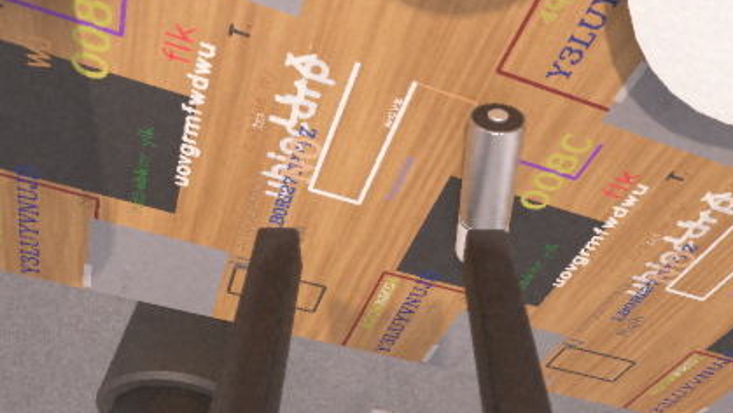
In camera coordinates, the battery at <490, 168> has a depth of 20cm.
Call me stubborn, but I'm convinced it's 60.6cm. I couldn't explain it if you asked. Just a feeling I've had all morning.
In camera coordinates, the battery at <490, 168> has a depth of 20cm.
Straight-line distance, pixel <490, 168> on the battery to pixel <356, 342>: 15cm.
